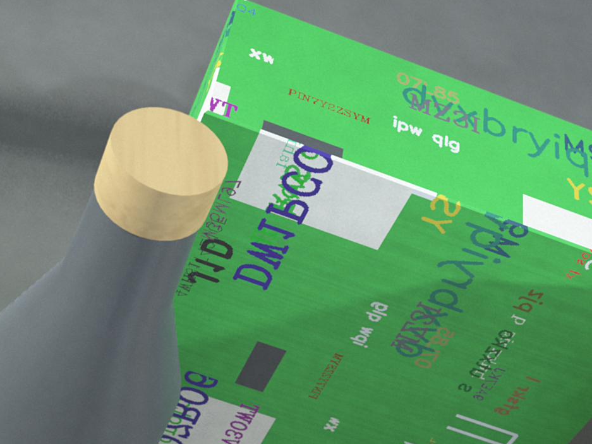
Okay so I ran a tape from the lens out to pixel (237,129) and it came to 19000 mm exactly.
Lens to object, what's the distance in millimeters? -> I think there's been a mix-up: it looks like 376 mm, not 19000 mm.
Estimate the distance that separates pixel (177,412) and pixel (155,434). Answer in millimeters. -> 98 mm
